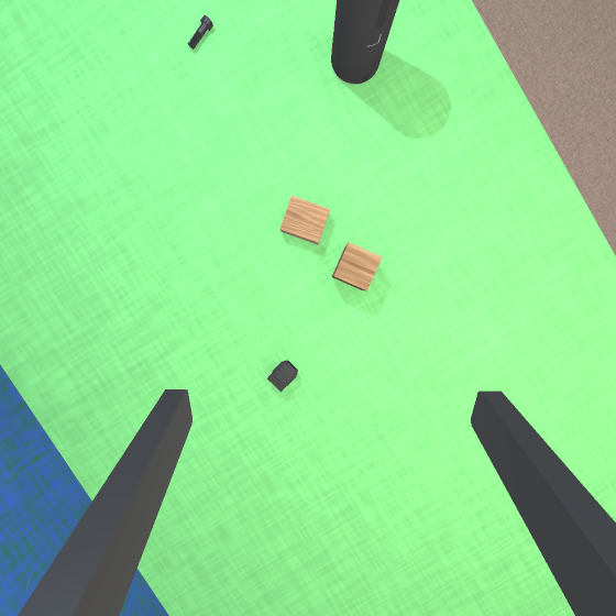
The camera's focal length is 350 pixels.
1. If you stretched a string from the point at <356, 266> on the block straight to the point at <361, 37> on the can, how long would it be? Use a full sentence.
A straight line from the point at <356, 266> on the block to the point at <361, 37> on the can would be 204 millimeters long.
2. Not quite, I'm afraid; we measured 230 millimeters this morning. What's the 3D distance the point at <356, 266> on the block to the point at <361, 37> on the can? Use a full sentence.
A string stretched from the point at <356, 266> on the block to the point at <361, 37> on the can would measure 230 millimeters.
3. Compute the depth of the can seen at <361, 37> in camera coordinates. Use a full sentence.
Measured from the camera, the can seen at <361, 37> is 354 millimeters away.
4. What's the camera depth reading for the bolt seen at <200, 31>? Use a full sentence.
The bolt seen at <200, 31> is at a depth of 425 millimeters.
